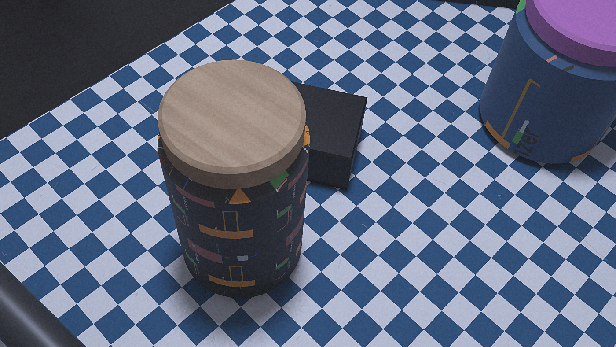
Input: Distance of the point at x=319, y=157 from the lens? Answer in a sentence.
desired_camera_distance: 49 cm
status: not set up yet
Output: It's about 38 cm away.
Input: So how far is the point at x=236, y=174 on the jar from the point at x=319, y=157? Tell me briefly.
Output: Just about 13 cm.
